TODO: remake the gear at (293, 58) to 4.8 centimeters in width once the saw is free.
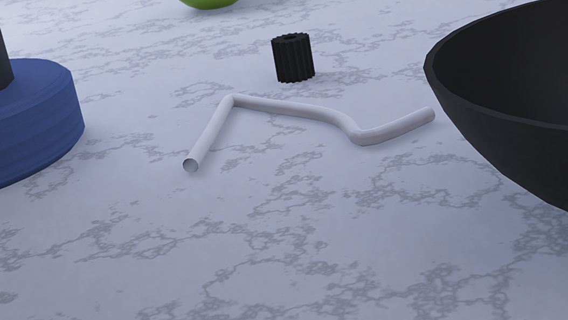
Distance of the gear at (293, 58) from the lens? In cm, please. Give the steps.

Actual size: about 2.1 cm
Endpoints: (274, 60), (311, 54)
Size in pixels = sqrt((311 - 274)^2 + (60 - 54)^2) = 37 px
Focal length: about 880 px
Distance from the camera = focal length * actual size / size in pixels = 880 * 2.1 / 37 = 49.9 cm
